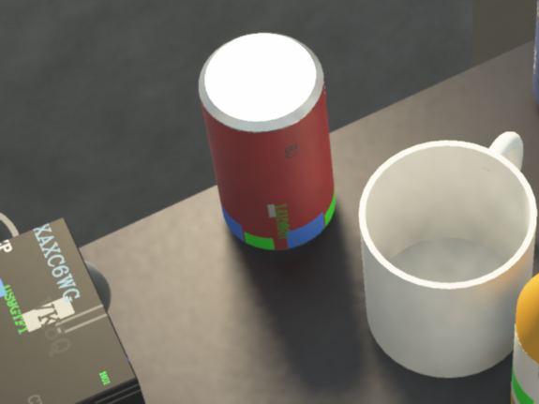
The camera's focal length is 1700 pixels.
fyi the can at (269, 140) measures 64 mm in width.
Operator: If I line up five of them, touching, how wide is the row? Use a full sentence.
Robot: It works out to 320 mm.
